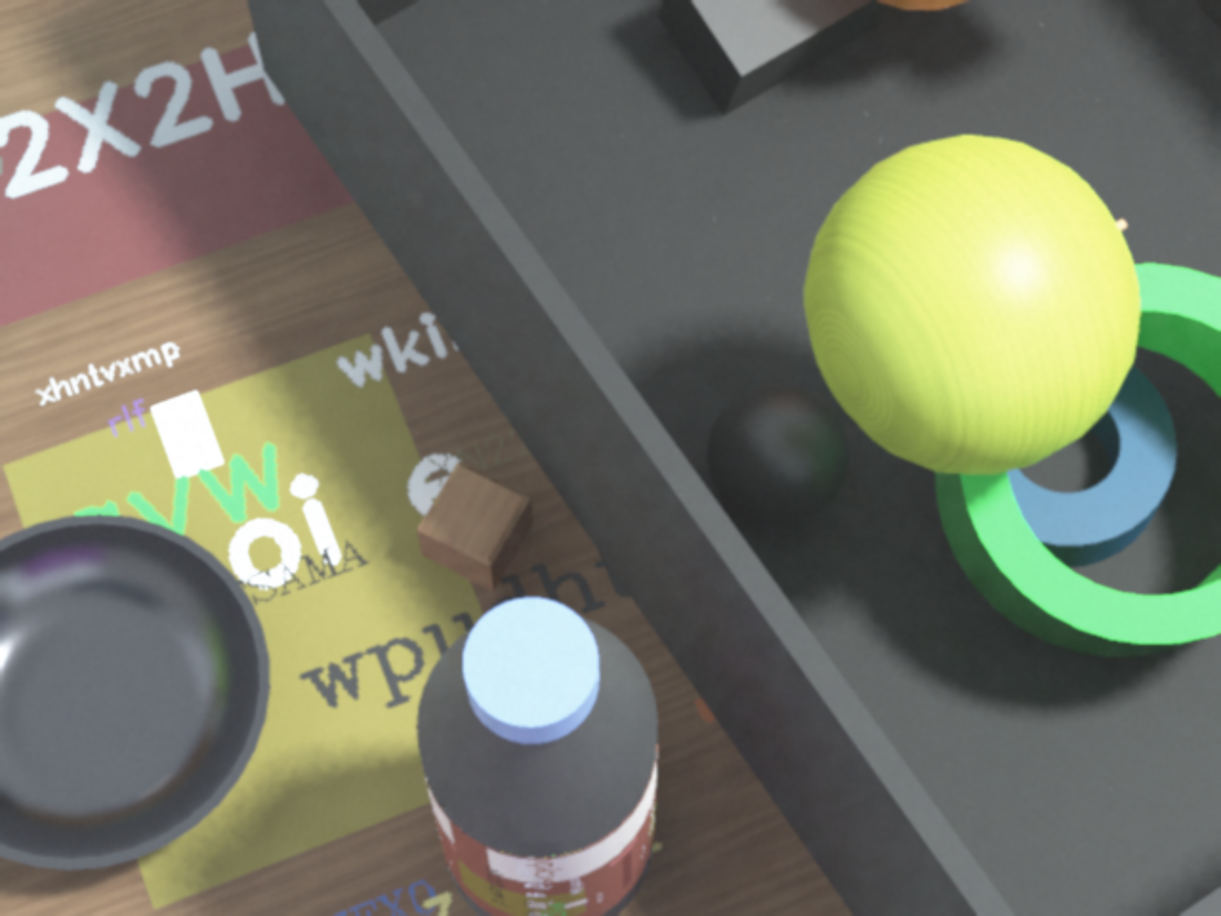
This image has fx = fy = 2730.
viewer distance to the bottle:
62 centimetres
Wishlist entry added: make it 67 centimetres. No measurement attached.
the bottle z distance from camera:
62 centimetres
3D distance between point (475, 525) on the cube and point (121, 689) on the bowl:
11 centimetres
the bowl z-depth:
76 centimetres
